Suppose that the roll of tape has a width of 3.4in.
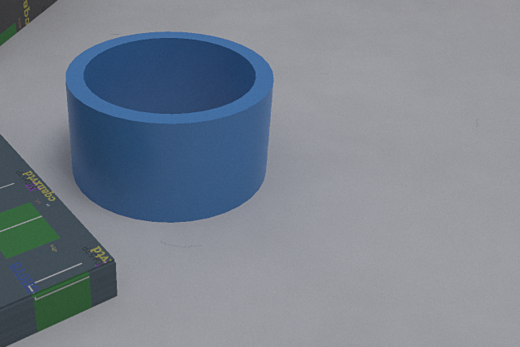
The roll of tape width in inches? 3.4in
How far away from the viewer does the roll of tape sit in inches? roughly 11.4in
